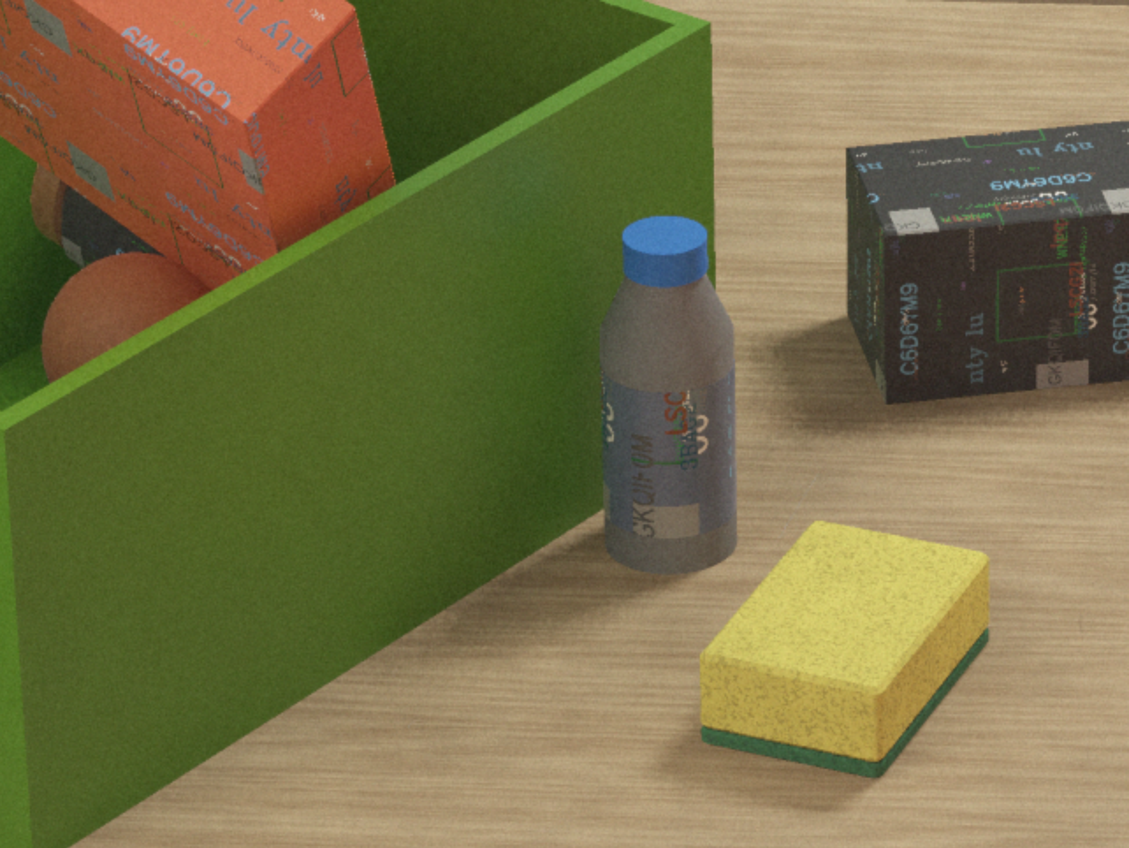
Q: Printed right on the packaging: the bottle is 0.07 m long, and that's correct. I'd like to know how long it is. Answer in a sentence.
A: It's 0.07 m, as stated.
